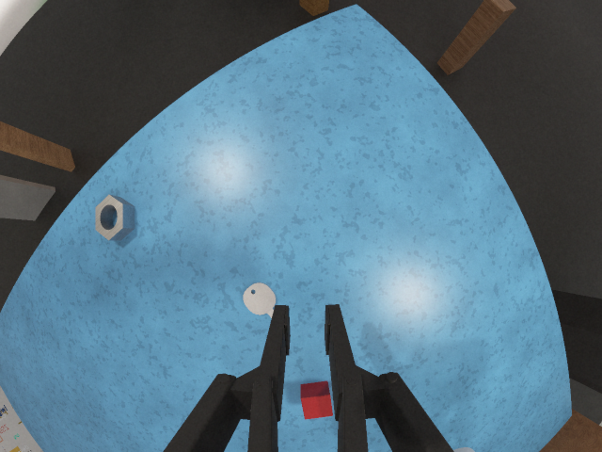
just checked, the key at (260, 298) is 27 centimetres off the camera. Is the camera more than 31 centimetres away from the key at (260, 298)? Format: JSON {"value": false}
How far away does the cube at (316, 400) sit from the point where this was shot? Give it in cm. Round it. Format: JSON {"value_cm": 24}
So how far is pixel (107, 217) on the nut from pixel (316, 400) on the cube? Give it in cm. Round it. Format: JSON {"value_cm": 33}
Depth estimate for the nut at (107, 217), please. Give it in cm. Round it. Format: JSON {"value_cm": 27}
